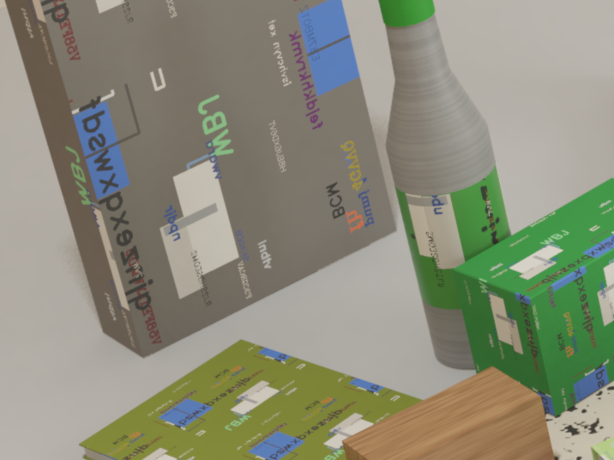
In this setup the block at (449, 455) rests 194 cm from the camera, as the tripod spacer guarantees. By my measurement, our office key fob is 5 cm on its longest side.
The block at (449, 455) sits 194 cm from the camera.
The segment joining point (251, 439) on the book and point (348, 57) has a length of 39 cm.
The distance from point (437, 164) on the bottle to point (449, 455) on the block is 25 cm.
